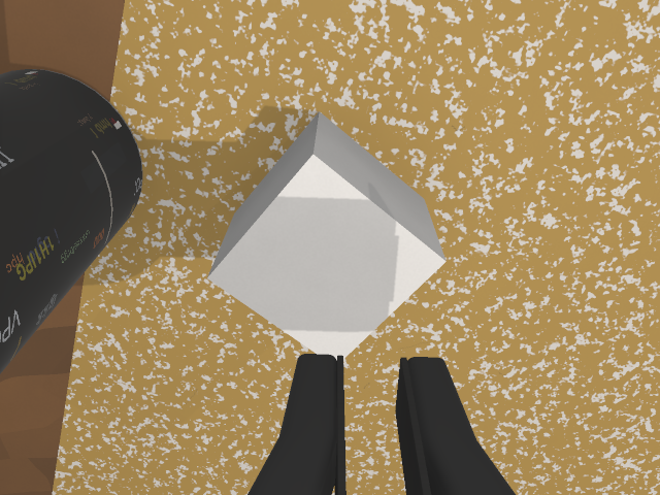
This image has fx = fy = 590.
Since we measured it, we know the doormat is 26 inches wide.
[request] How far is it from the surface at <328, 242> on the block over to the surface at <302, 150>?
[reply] 1.2 inches
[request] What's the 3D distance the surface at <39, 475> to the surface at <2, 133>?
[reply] 8.2 inches
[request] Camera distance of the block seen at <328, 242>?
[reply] 6.8 inches
